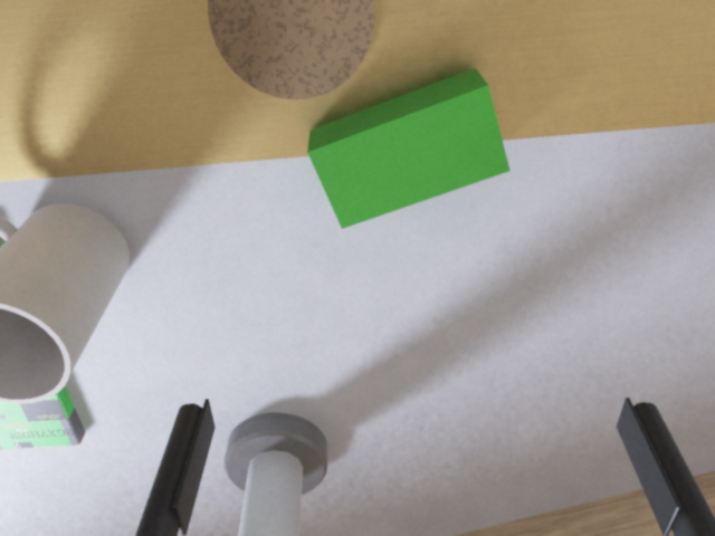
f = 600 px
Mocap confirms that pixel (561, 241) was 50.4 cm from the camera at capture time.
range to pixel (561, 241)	50.4 cm
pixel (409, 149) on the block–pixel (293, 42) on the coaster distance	10.6 cm
